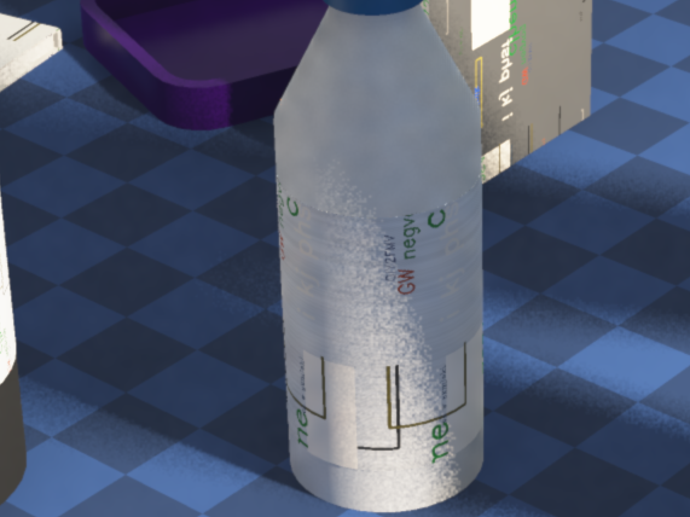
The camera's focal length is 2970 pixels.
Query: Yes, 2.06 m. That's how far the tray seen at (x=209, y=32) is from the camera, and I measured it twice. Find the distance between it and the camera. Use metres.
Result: 2.06 m
